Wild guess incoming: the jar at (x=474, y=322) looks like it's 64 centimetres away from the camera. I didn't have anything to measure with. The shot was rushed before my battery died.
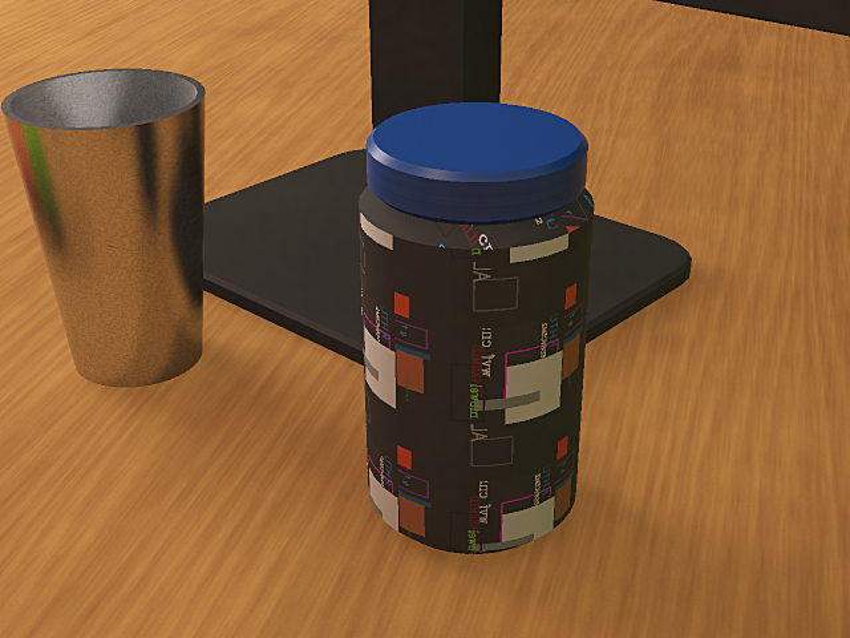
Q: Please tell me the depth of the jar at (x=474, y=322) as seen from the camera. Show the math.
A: True size ≈ 6.6 cm
Edges: (363, 328), (586, 328)
Size in the image = 586 - 363 = 223 px
Focal length ≈ 1220 px
Distance from the camera = focal length × true size / size in the image = 1220 × 6.6 / 223 = 36.1 cm
